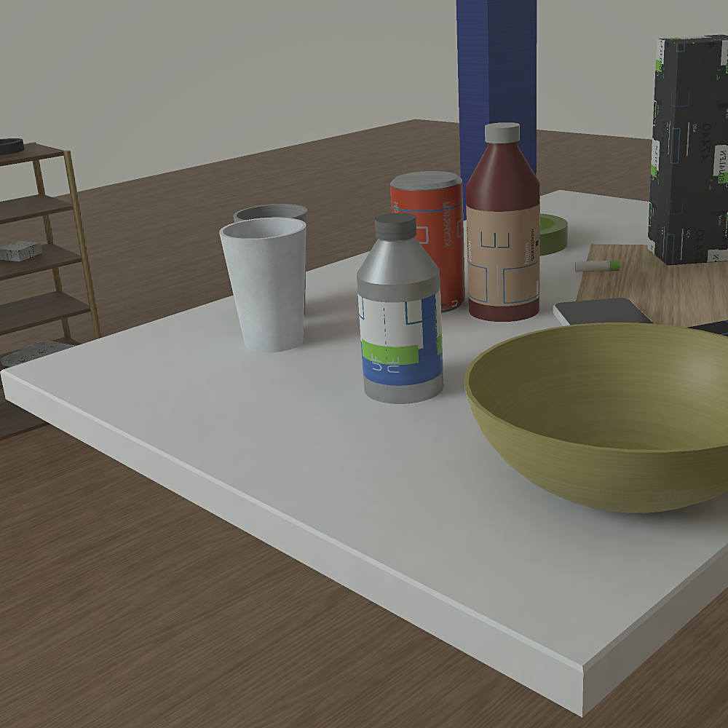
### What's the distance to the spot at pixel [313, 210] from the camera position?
Roughly 469.6 centimetres.

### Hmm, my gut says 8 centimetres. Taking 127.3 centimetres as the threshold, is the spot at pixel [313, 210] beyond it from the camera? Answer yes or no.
yes

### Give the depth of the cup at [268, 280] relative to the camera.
The camera is 84.3 centimetres from the cup at [268, 280].

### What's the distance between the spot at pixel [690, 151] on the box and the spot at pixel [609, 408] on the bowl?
approx 41.6 centimetres

